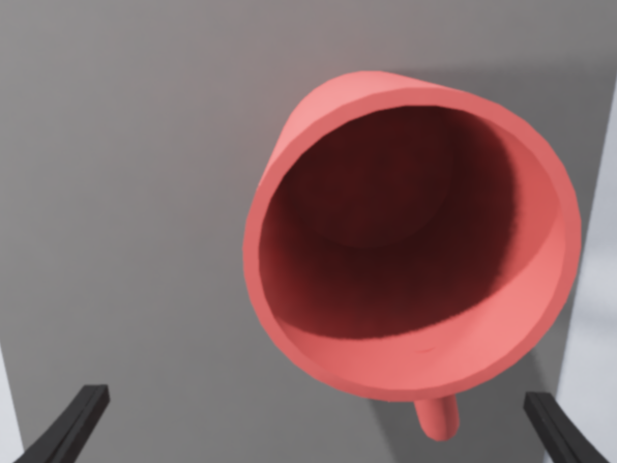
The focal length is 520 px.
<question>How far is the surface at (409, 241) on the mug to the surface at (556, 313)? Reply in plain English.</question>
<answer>I'd say 8.5 centimetres.</answer>
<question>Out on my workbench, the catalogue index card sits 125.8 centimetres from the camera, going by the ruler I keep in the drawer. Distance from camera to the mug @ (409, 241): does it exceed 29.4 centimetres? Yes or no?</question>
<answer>no</answer>
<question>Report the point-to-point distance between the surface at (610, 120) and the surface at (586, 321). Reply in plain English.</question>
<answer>roughly 8 centimetres</answer>
